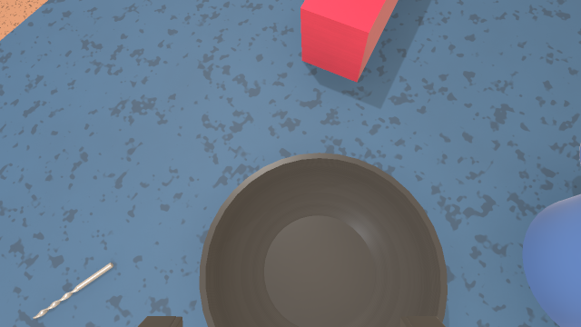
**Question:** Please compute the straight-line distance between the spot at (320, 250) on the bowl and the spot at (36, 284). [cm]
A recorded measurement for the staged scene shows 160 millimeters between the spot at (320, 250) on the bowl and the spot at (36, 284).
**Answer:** 16 cm.

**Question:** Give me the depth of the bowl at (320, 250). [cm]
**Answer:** About 18.9 cm.

